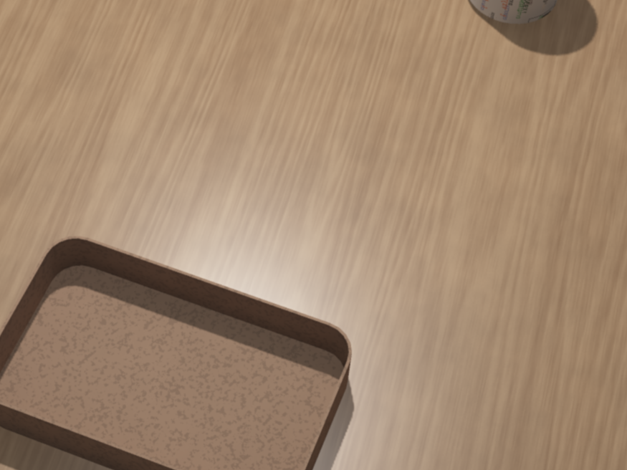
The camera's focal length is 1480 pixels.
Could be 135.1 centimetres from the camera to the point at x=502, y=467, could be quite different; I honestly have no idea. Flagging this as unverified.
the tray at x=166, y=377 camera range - 106.9 centimetres.
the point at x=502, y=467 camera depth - 104.6 centimetres.
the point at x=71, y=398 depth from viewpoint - 105.6 centimetres.
